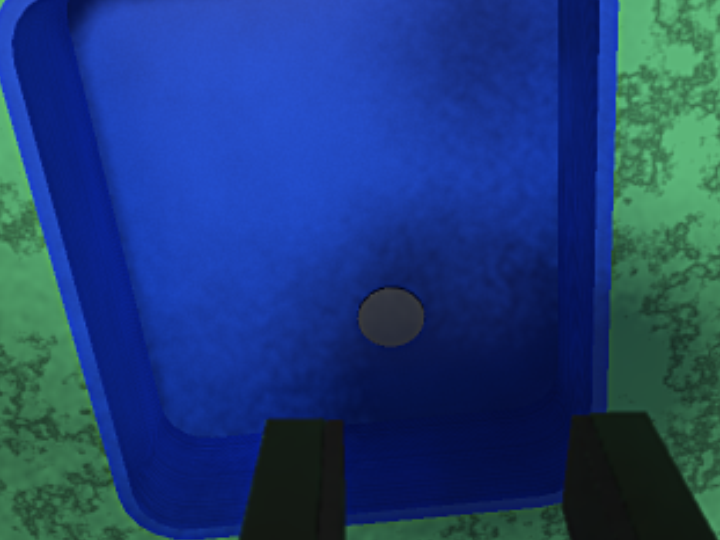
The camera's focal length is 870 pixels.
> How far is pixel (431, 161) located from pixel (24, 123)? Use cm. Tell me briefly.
Estimated: 11.8 centimeters.
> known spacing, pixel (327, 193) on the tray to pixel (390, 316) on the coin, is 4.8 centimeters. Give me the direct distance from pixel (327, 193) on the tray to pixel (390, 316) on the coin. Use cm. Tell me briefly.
4.8 centimeters, as you mentioned.
